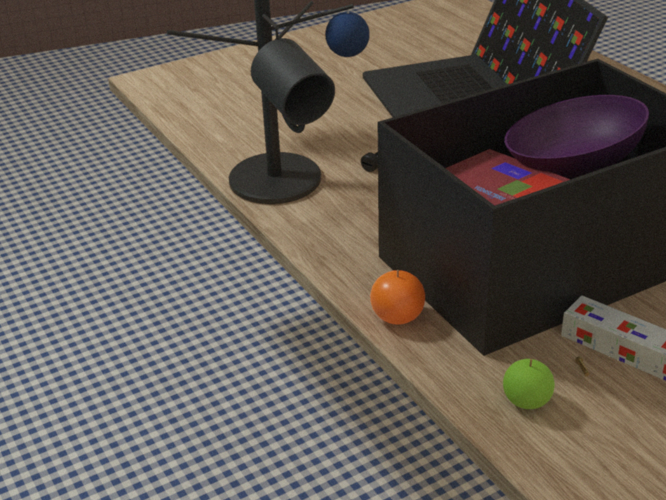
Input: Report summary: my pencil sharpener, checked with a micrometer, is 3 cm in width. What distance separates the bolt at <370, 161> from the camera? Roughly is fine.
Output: 167 cm
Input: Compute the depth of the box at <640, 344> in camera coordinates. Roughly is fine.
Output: 124 cm
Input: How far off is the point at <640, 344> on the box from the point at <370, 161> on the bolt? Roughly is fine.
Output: 59 cm
